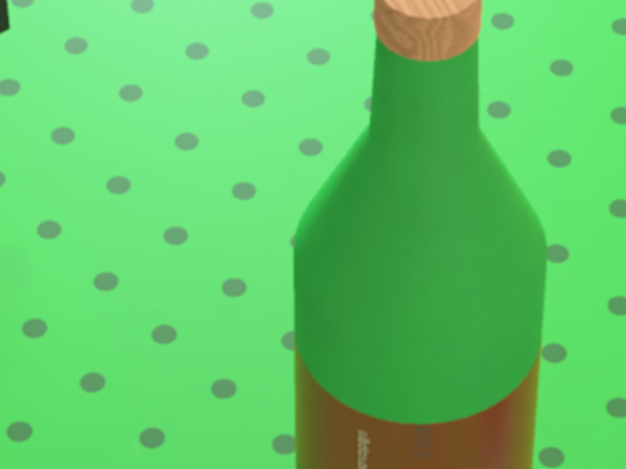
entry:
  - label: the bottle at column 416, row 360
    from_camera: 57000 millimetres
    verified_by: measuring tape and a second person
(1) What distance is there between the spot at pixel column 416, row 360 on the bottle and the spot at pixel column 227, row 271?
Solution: 265 millimetres
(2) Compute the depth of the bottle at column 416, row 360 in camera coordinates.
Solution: That 57000 millimetres doesn't fit this picture. I'd estimate 1061 millimetres.
